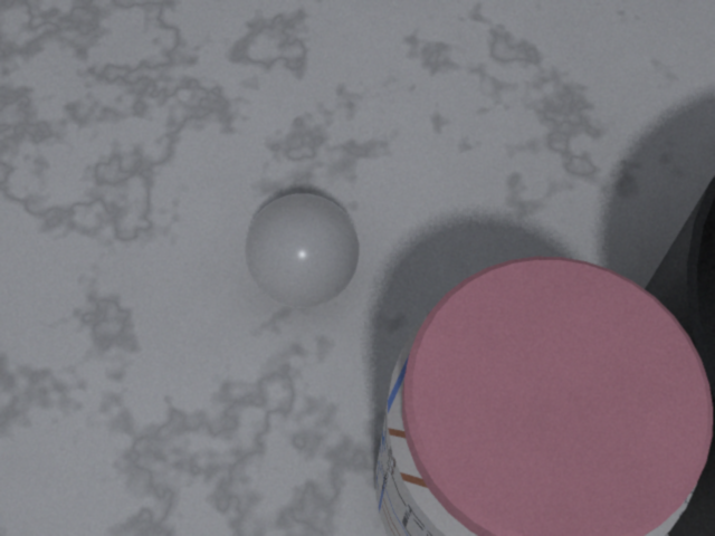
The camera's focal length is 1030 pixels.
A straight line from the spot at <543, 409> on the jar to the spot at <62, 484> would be 18.8 cm long.
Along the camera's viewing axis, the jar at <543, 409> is 27 cm out.
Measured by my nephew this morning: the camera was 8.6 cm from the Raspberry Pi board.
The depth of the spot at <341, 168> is 42.7 cm.
